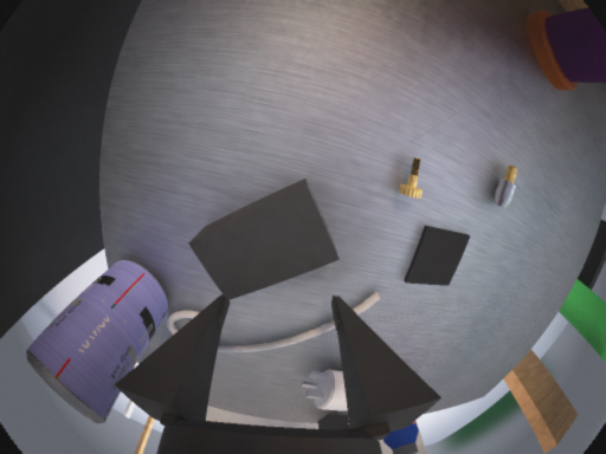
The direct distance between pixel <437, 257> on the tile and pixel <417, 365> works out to 15.6 centimetres.
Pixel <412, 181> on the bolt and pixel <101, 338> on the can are 20.9 centimetres apart.
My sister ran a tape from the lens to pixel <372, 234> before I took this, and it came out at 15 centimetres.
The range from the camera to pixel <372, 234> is 15 centimetres.
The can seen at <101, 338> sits 8.6 centimetres from the camera.
